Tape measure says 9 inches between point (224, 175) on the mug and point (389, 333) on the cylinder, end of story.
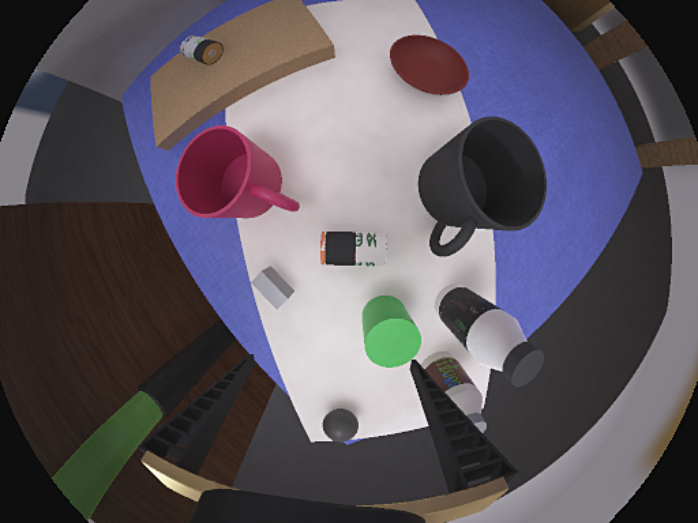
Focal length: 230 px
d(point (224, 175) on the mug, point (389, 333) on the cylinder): 9 inches
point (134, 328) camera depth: 13 inches
